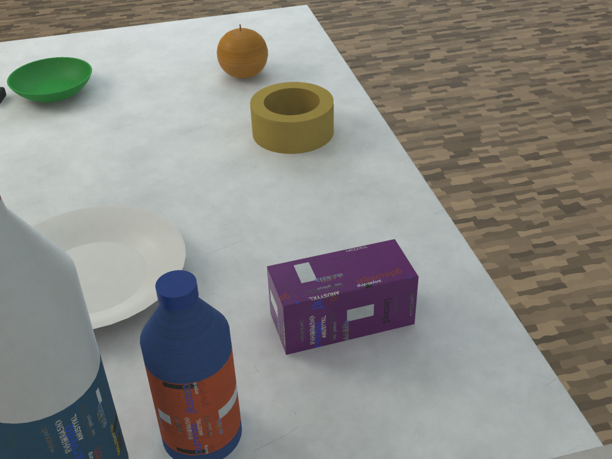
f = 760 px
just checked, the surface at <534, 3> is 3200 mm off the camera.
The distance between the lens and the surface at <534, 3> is 3200 mm.
